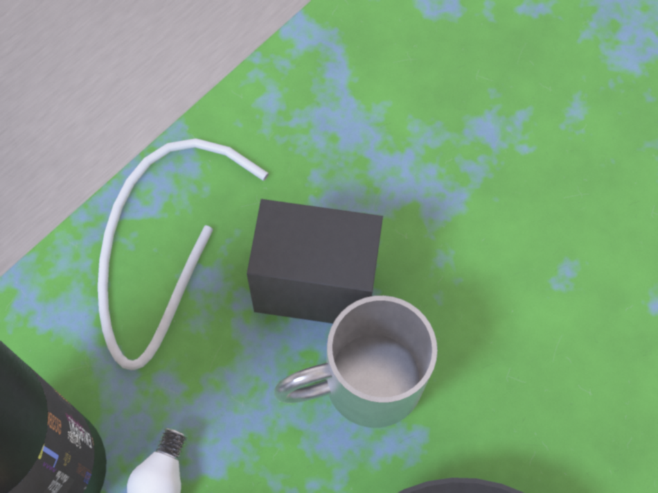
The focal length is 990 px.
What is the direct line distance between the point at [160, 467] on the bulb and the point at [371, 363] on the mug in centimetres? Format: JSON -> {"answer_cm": 15.8}
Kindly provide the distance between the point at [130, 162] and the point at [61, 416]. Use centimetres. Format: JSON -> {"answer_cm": 24.9}
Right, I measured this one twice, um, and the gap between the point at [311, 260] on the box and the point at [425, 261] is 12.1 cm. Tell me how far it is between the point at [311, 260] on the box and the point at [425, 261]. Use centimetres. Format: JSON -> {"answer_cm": 12.1}
